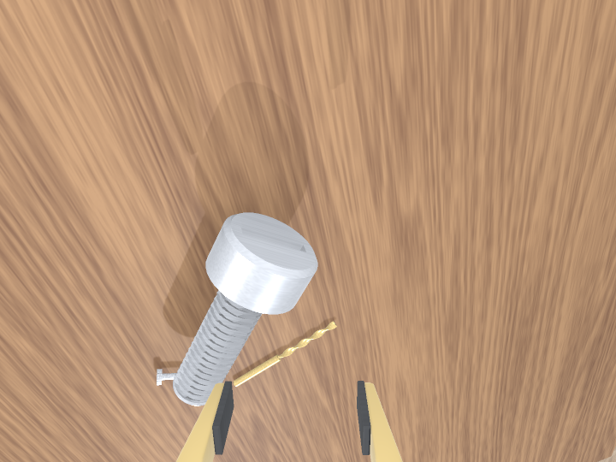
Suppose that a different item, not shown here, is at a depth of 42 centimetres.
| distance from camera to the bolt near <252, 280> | 15 centimetres |
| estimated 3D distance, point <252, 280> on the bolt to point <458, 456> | 28 centimetres |
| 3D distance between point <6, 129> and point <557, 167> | 21.8 centimetres |
